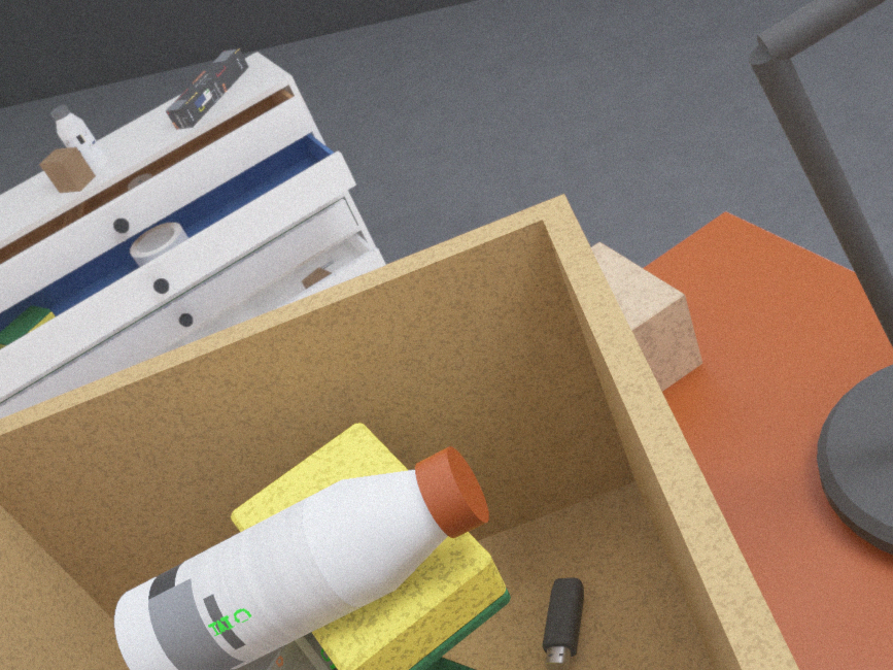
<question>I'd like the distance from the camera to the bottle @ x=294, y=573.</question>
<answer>approximately 14.2 inches</answer>
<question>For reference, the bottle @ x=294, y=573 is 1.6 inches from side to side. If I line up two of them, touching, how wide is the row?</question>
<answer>3.2 inches</answer>
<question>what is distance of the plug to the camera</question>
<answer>approximately 18.1 inches</answer>
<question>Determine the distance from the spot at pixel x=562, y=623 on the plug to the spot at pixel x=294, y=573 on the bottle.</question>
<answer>approximately 6.1 inches</answer>
